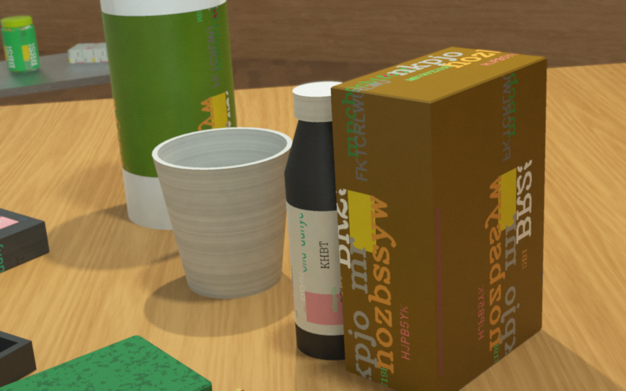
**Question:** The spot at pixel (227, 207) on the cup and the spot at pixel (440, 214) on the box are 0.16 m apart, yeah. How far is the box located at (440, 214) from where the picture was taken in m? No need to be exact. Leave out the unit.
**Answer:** 0.44

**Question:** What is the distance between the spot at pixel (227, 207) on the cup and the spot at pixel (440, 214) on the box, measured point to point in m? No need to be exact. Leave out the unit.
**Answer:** 0.16

